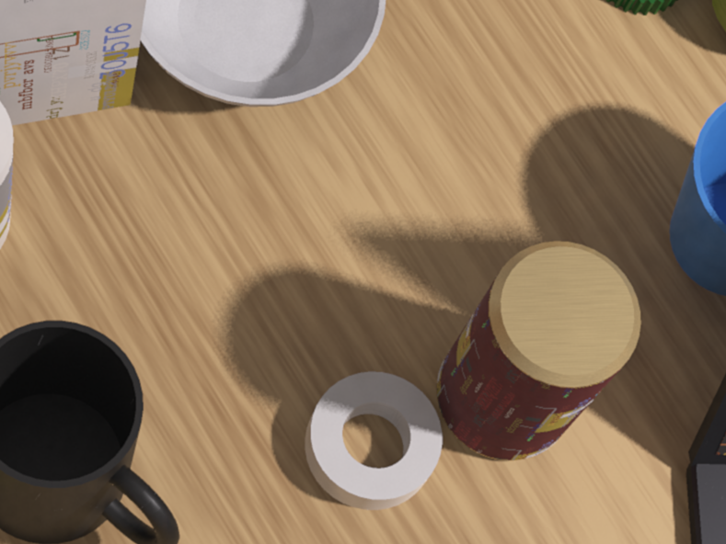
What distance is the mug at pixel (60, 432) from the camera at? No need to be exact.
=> 99 cm
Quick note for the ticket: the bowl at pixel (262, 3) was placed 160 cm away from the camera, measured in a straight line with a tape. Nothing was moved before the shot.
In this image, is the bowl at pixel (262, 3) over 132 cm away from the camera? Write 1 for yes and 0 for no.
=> 1
